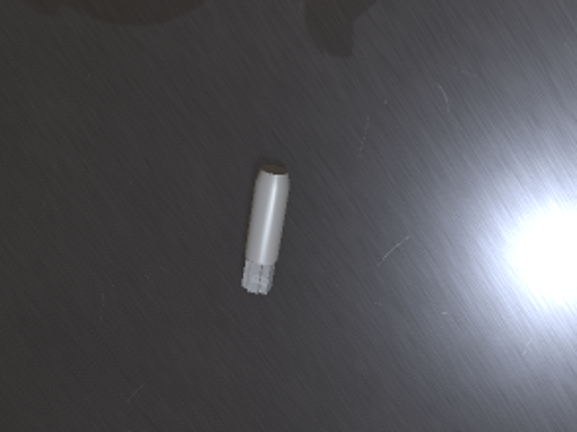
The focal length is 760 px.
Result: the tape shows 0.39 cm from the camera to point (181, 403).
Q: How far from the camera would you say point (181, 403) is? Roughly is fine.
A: 0.39 cm can't be right. It looks like about 0.39m.
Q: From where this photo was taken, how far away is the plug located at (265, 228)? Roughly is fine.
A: Maybe 0.32m.
